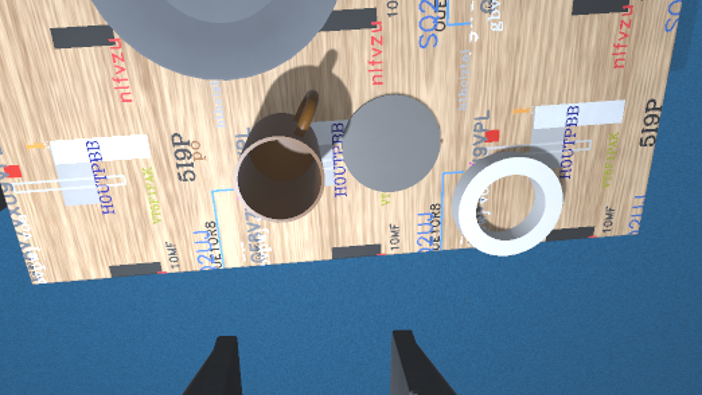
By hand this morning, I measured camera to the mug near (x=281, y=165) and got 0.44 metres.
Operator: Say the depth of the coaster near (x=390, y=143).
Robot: 0.445 metres
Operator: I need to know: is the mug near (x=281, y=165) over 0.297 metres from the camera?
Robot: Yes
